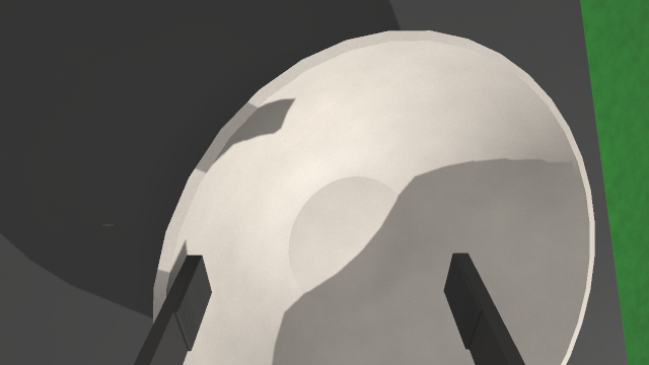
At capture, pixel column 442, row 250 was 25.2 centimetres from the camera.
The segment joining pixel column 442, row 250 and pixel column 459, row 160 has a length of 6.9 centimetres.
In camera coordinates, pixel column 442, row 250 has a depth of 25.2 centimetres.
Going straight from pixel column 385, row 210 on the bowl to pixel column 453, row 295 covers 11.1 centimetres.
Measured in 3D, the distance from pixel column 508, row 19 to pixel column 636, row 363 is 314.4 centimetres.
